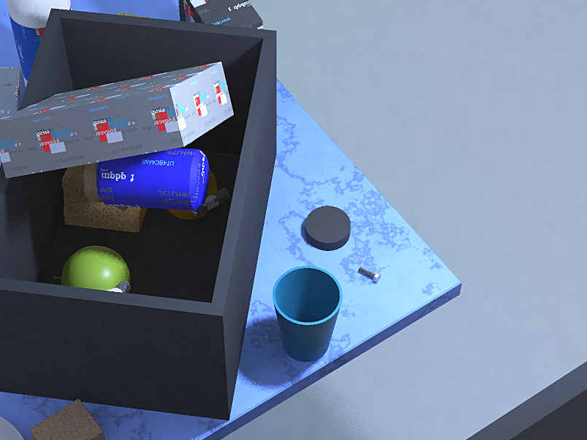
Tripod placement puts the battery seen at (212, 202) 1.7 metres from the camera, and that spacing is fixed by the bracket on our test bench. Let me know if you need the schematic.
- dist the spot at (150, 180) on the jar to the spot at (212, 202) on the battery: 0.2 metres
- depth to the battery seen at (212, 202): 1.7 metres
